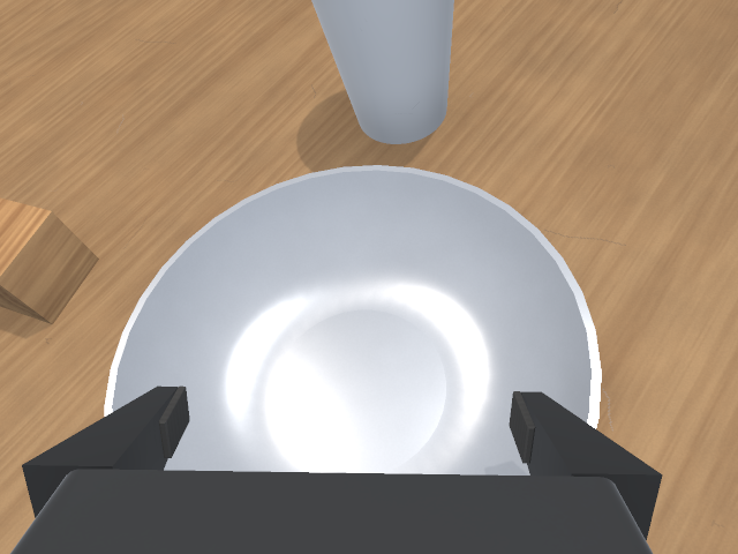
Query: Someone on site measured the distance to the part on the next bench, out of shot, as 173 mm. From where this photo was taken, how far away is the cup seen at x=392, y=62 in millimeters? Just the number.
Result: 262
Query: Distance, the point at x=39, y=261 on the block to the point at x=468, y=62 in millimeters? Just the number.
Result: 250
